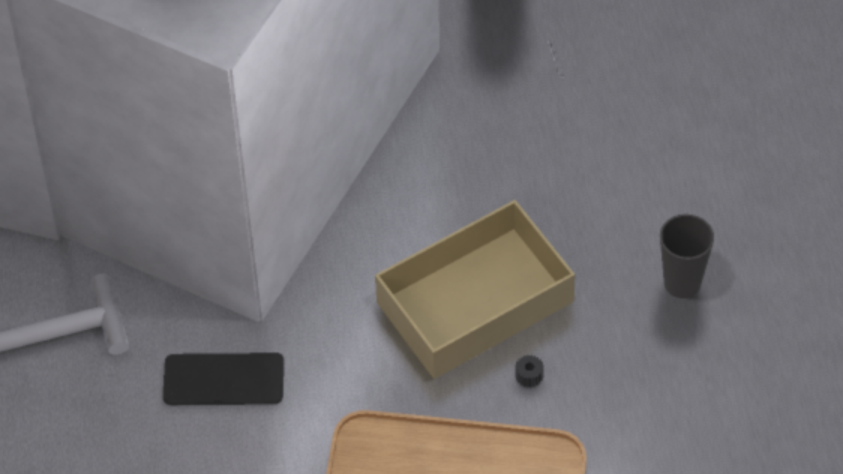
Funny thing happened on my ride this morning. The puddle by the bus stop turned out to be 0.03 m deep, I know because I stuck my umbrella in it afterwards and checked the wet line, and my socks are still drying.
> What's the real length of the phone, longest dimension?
0.15 m
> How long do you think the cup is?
0.11 m
